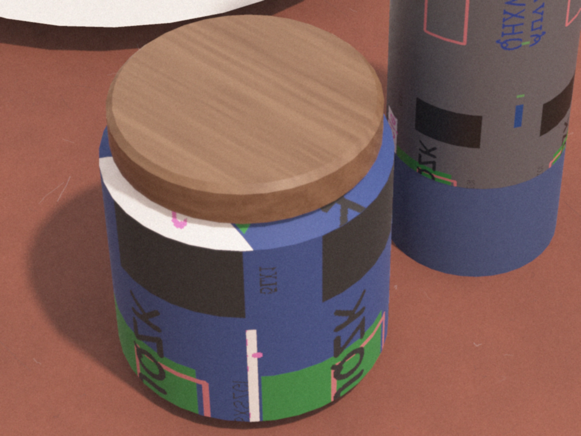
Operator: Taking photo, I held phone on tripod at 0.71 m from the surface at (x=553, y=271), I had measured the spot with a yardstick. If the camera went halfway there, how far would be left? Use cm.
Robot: 35.5 cm
